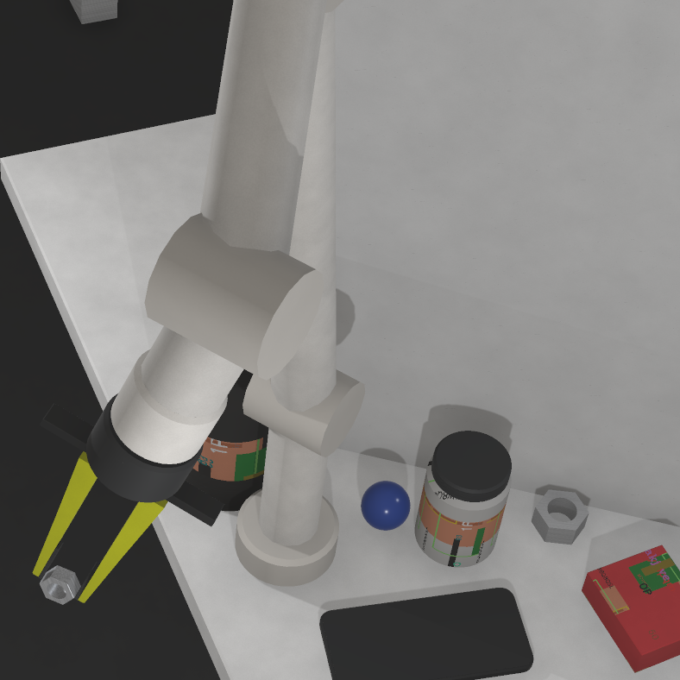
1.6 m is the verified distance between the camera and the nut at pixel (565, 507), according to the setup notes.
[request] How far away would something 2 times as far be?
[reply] 3.2 m
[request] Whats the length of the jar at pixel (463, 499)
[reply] roughly 0.1 m
